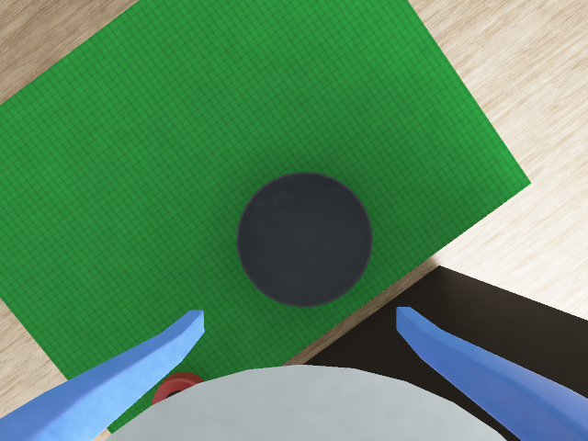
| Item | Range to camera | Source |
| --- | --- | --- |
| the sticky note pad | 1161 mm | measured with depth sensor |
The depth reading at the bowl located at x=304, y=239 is 421 mm.
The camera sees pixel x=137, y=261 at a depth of 422 mm.
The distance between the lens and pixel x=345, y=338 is 1032 mm.
